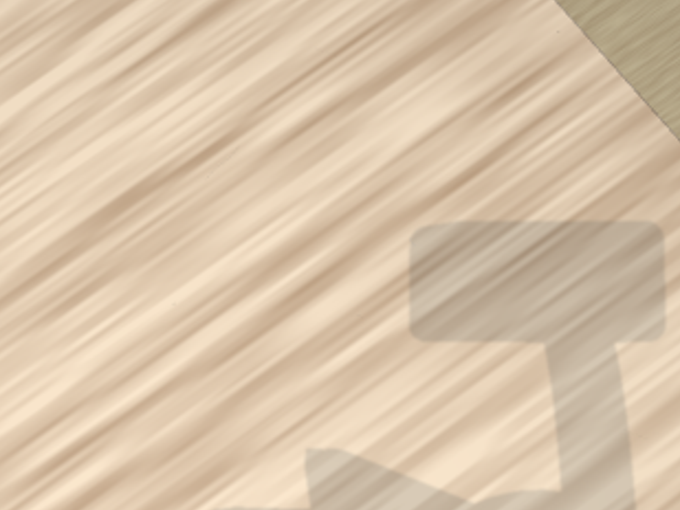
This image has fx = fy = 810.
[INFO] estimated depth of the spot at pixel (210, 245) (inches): 10.7
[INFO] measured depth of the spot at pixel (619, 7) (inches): 53.1
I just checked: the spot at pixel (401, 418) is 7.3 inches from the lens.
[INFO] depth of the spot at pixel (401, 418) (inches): 7.3
